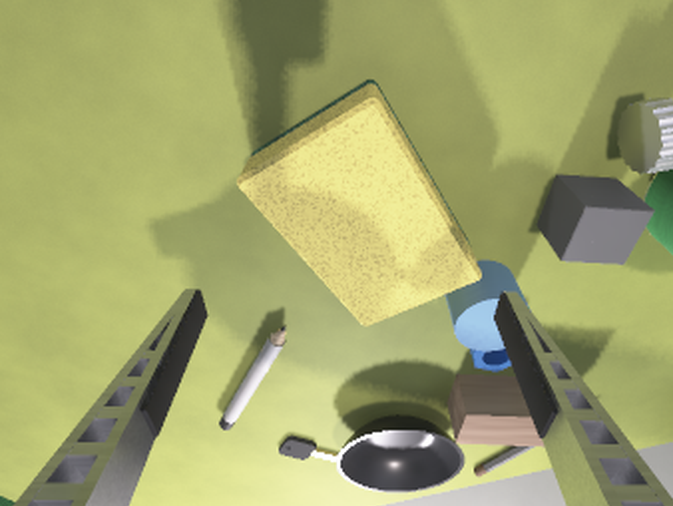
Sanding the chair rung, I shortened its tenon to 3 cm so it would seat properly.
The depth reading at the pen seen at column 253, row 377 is 26 cm.
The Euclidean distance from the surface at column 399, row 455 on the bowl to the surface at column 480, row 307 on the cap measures 19 cm.
